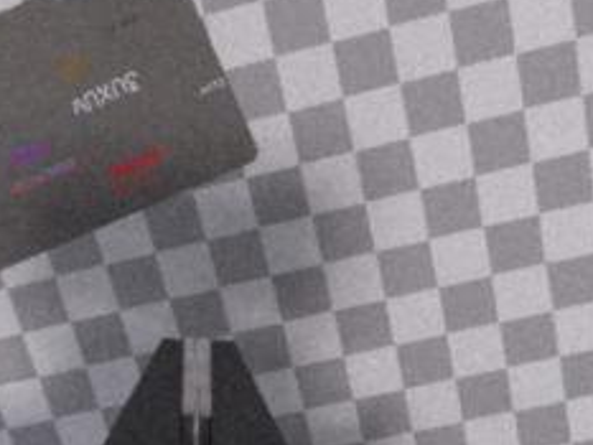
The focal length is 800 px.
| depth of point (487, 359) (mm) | 209 |
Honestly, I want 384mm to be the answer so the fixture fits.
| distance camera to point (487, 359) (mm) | 209 |
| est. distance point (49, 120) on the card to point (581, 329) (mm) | 137 |
